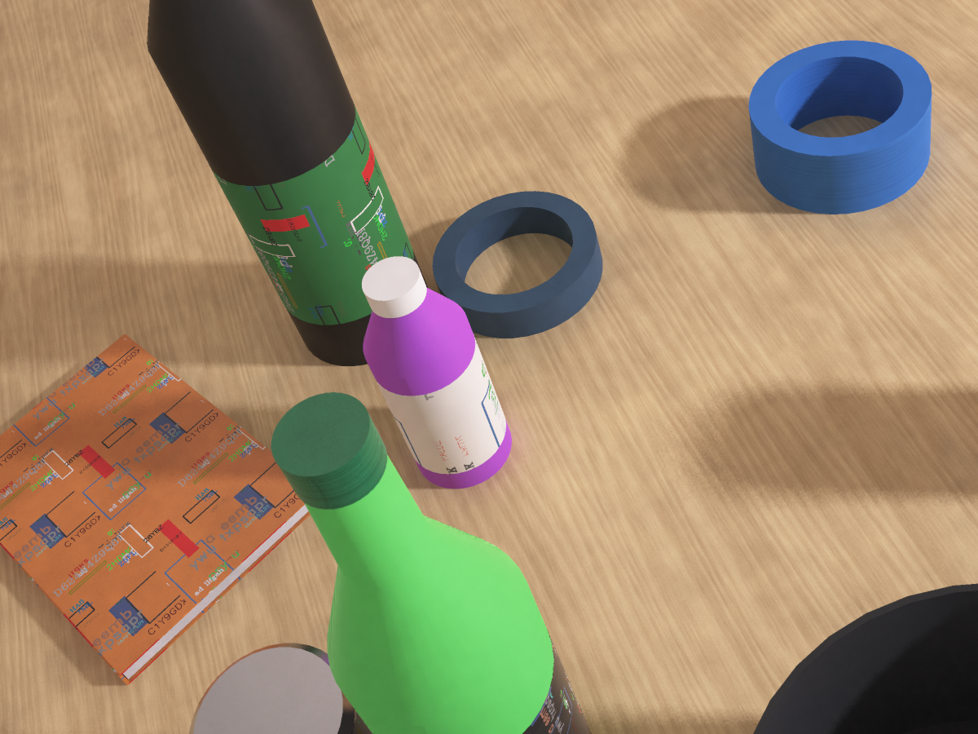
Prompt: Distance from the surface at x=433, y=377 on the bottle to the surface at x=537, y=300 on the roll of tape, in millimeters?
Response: 139

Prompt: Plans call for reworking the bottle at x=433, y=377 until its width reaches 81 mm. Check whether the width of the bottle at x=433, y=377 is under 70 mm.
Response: yep

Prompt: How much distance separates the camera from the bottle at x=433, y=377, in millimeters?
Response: 648

